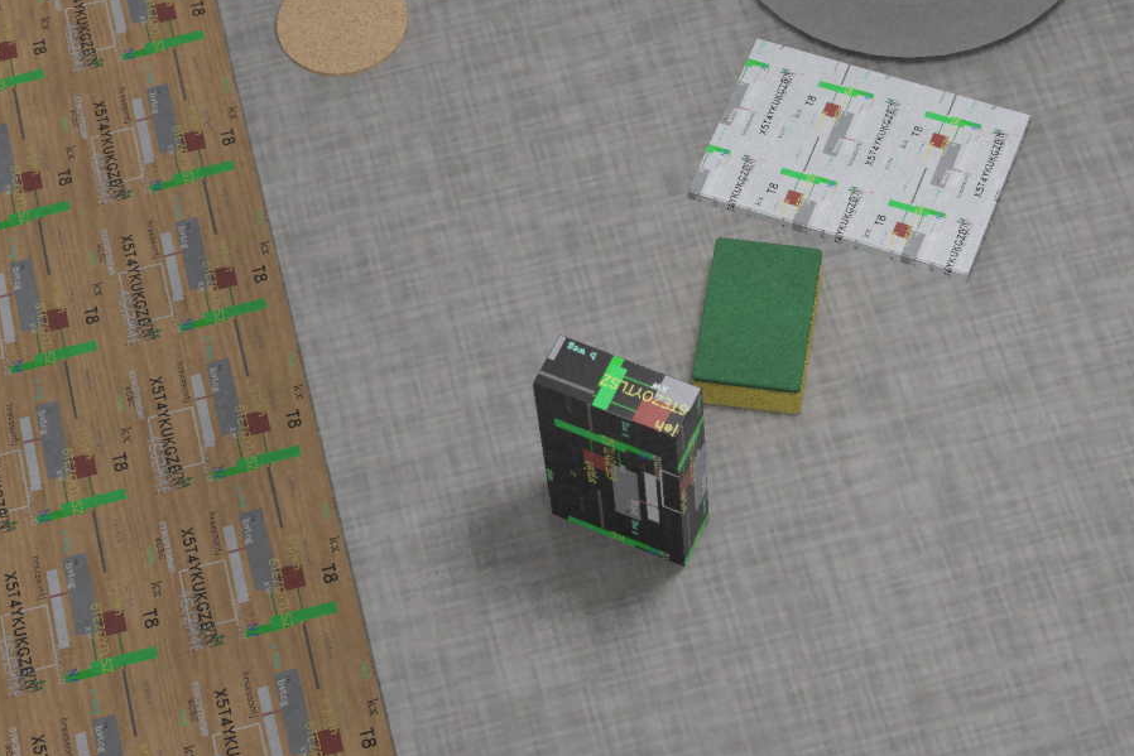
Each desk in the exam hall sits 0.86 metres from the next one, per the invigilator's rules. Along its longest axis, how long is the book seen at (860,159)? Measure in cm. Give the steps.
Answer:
Distance from the camera: about 204.0 cm
Edge pixels: (722, 116), (999, 199)
Span in the image = sqrt((999 - 722)^2 + (199 - 116)^2) = 289 px
Focal length: about 2990 px
True span = distance from the camera * span in the image / focal length = 204.0 * 289 / 2990 = 19.7 cm
